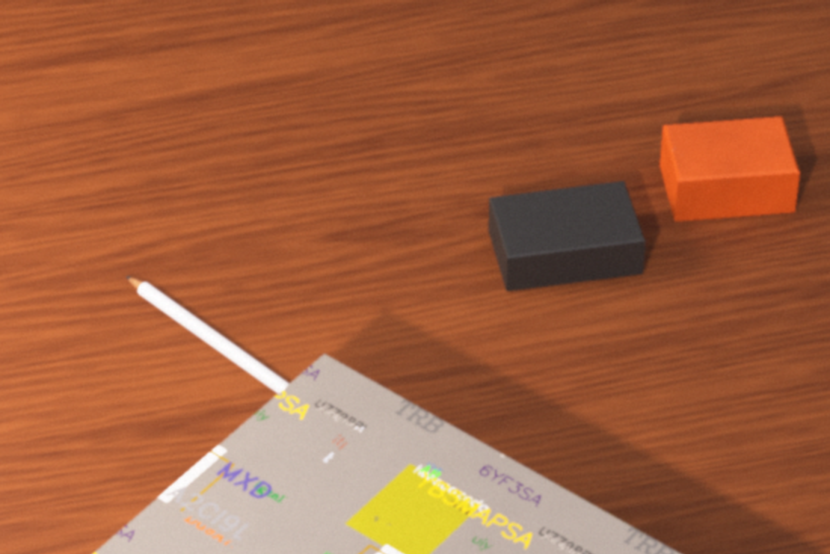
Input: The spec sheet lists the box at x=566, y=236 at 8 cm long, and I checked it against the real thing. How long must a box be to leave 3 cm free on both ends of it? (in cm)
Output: 14 cm
